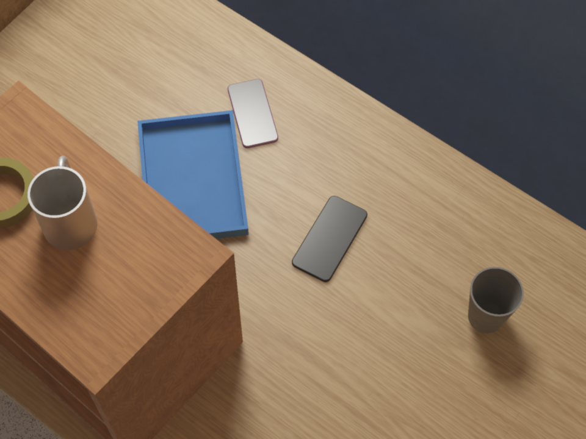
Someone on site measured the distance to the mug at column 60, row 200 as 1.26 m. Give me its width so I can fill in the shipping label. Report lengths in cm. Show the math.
Distance from the camera = 126.0 cm (your figure)
Edges: (36, 217), (88, 193)
Apparent size = sqrt((88 - 36)**2 + (217 - 193)**2) = 57 px
Focal length ~ 1100 px
Physical size = distance from the camera * apparent size / focal length = 126.0 * 57 / 1100 = 6.5 cm
